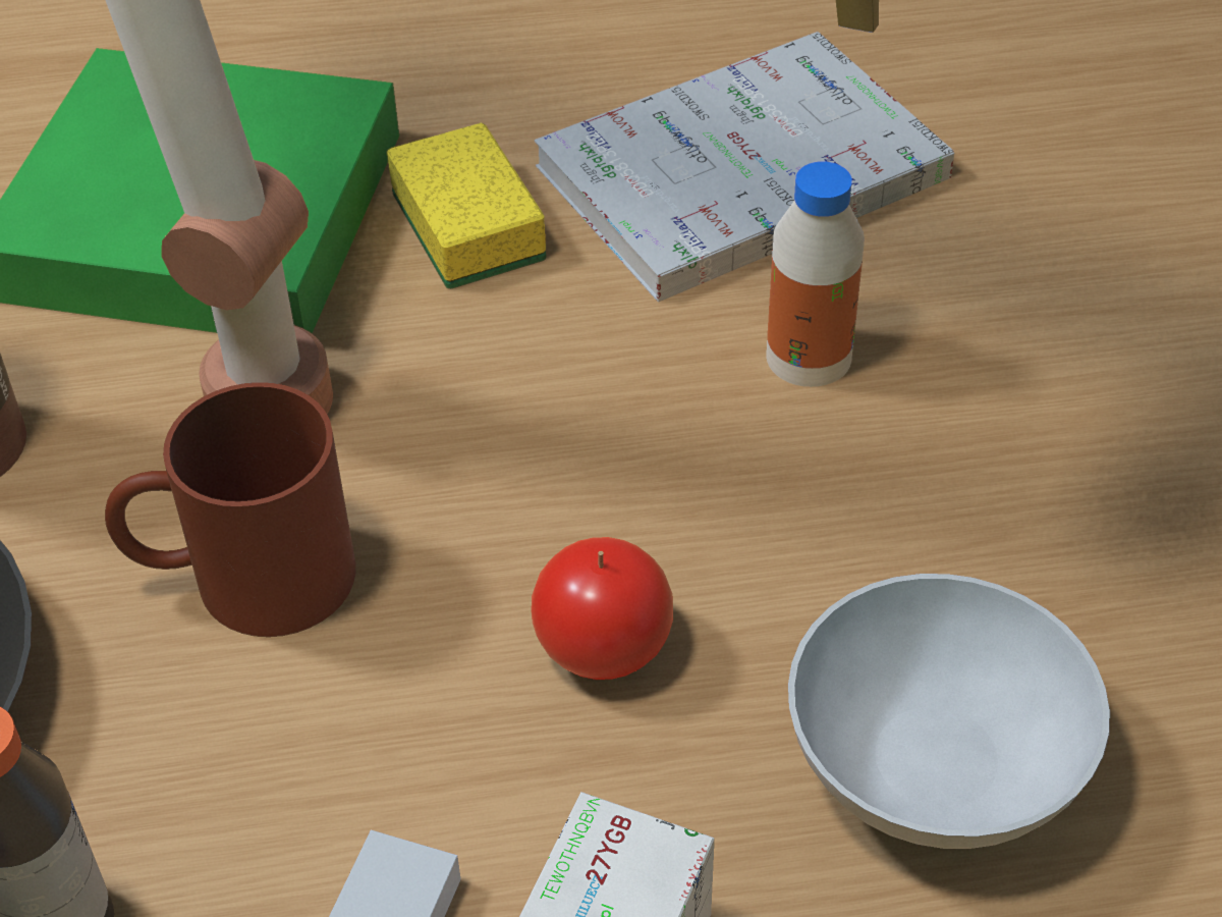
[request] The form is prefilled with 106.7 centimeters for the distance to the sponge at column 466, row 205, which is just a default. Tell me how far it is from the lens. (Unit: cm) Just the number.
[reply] 118.1
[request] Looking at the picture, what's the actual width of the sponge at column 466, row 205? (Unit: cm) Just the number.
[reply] 7.2
